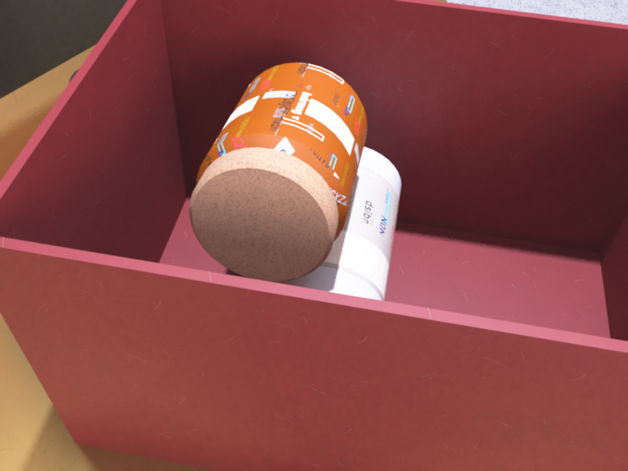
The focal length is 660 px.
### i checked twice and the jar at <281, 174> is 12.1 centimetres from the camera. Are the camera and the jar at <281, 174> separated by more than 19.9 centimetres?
no

